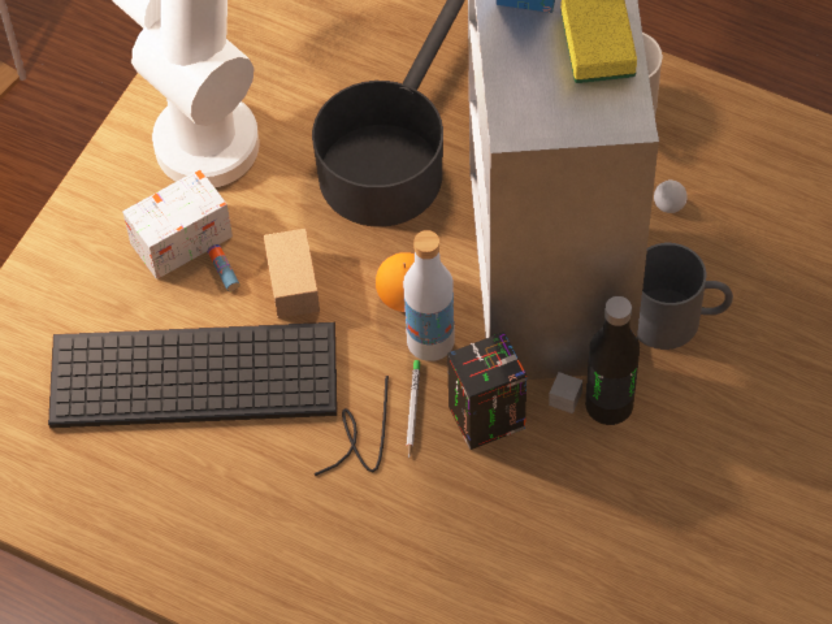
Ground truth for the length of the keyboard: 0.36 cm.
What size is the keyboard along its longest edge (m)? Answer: I think there's been a mix-up: it looks like 0.36 meters, not 0.36 cm.
